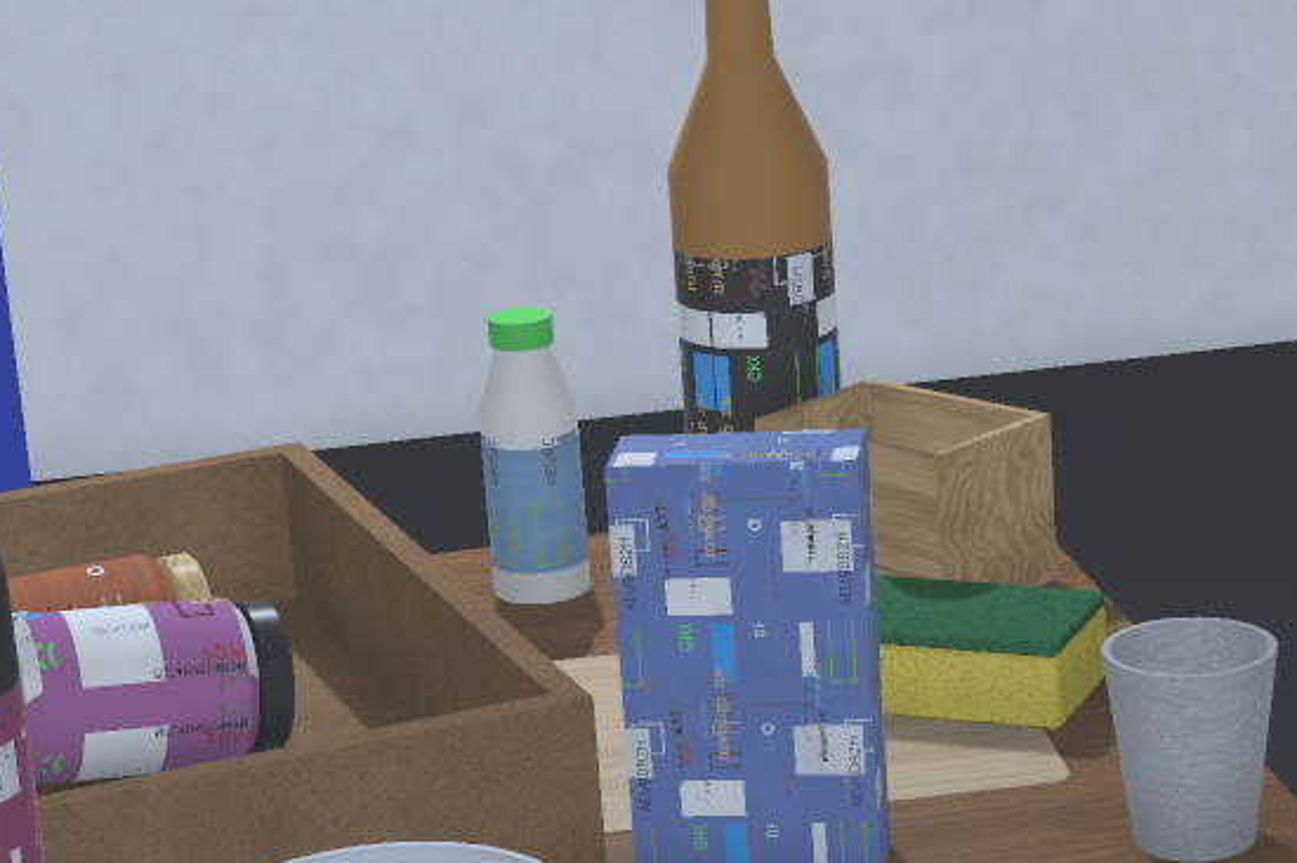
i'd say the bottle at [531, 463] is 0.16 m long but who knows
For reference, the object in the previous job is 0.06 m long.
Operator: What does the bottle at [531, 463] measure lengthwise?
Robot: 0.14 m
